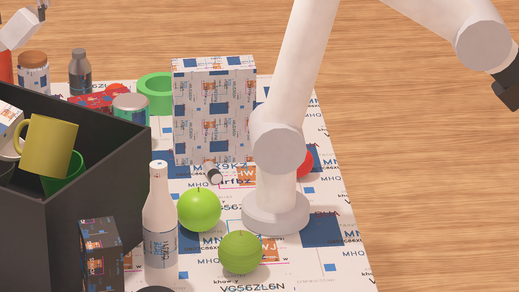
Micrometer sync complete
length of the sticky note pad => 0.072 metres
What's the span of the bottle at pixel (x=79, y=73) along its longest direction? 0.1 metres
